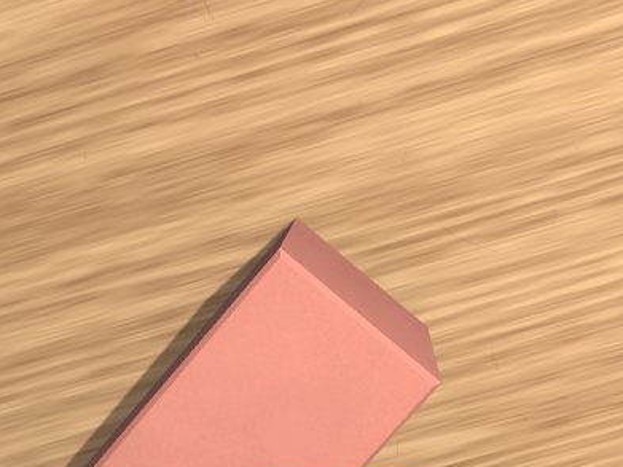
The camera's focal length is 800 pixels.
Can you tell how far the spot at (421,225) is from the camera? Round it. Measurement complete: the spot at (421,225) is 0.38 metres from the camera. 0.38 metres, as you mentioned.
